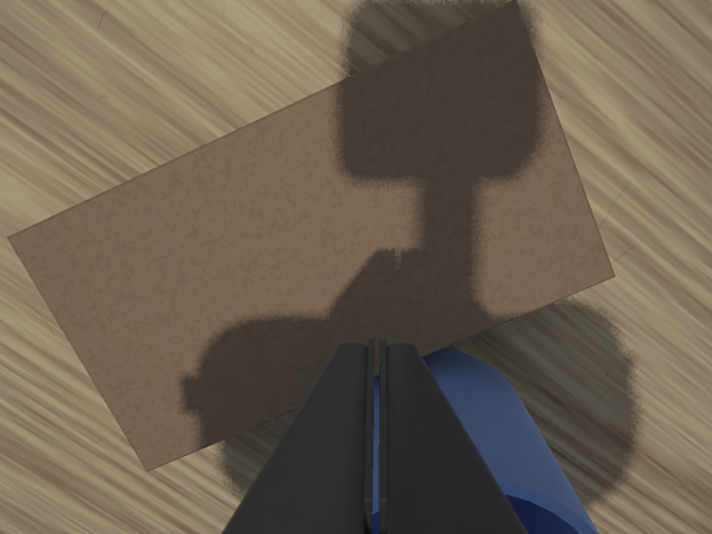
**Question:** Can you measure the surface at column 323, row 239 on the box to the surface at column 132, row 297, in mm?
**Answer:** 62 millimetres

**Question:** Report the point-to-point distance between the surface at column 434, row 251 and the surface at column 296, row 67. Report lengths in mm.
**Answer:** 75 millimetres

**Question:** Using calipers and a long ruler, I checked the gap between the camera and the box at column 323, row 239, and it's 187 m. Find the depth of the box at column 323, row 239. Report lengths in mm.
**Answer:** I think there's been a mix-up: it looks like 187 millimetres, not 187 m.

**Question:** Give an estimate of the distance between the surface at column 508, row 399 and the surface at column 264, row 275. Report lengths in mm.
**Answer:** 88 millimetres

